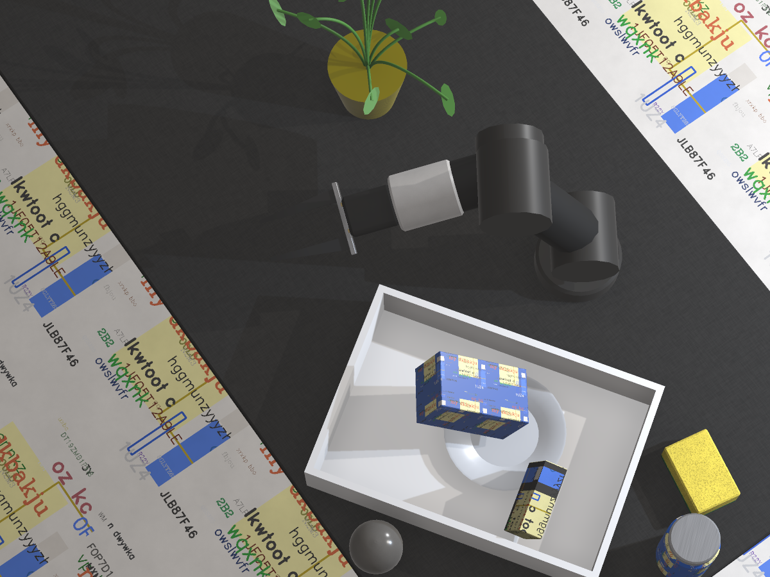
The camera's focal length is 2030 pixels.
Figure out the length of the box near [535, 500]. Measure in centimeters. The longest visible dimension of the box near [535, 500] is 10 cm.
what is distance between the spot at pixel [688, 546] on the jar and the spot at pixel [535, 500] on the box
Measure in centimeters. Between the spot at pixel [688, 546] on the jar and the spot at pixel [535, 500] on the box, the distance is 19 cm.
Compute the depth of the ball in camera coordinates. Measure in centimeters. The depth of the ball is 247 cm.
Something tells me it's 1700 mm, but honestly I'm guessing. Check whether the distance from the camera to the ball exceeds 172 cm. yes
